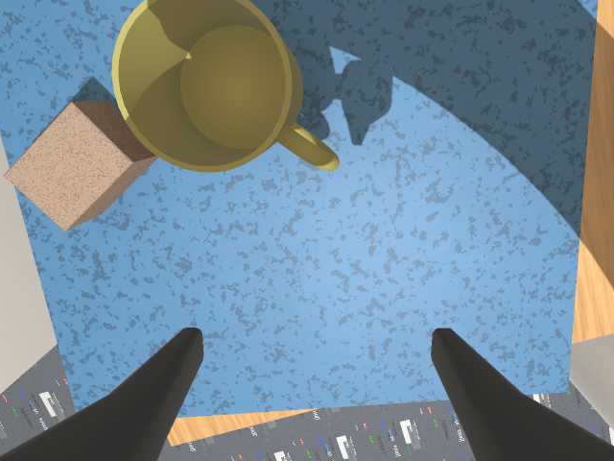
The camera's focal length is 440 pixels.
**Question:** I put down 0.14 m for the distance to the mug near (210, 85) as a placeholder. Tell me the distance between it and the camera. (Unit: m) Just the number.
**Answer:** 0.297

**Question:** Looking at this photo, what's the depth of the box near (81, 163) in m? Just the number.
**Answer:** 0.27

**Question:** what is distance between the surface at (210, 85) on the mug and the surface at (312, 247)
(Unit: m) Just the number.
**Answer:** 0.131

